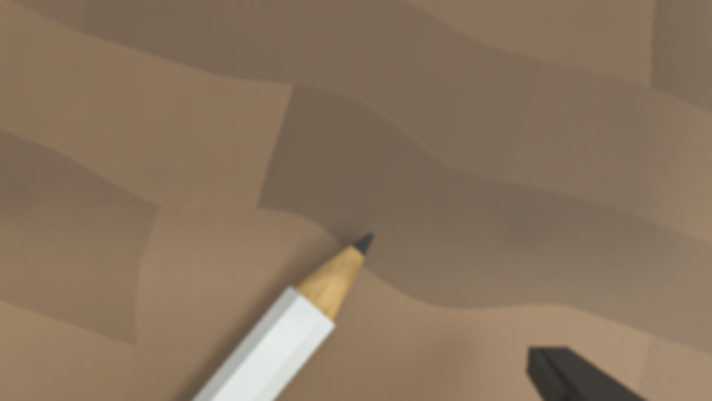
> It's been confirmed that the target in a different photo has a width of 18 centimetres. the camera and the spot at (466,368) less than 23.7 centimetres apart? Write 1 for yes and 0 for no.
1
